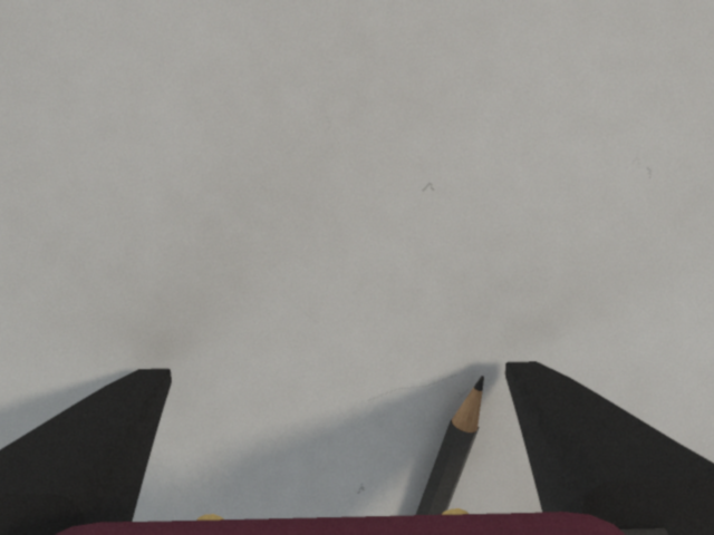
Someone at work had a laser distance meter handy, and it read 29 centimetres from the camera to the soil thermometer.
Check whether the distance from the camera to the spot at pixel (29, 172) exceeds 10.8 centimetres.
yes
